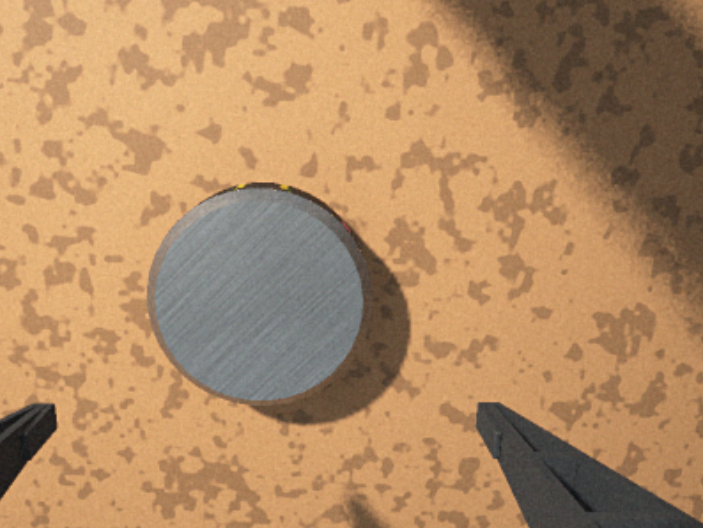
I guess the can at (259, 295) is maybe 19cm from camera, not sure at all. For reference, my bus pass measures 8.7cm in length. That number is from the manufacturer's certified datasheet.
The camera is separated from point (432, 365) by 28cm.
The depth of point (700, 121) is 27cm.
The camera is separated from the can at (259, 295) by 23cm.
